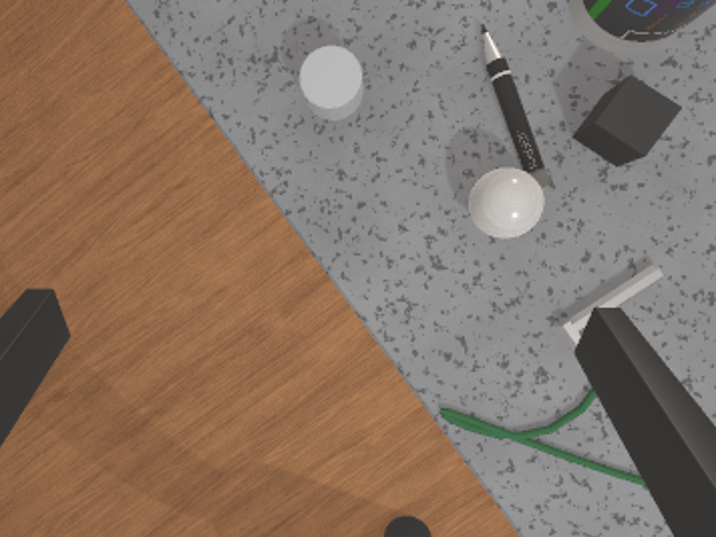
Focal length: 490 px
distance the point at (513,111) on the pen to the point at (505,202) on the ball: 58 mm
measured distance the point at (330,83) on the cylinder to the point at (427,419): 794 mm
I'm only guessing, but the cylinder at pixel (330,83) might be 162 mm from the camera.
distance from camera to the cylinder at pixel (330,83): 252 mm
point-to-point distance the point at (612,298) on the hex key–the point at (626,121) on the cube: 90 mm
